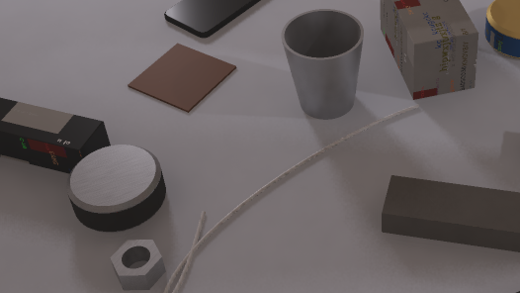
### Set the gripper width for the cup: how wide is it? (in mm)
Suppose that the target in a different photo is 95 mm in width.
71 mm

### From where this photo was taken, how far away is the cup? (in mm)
880 mm

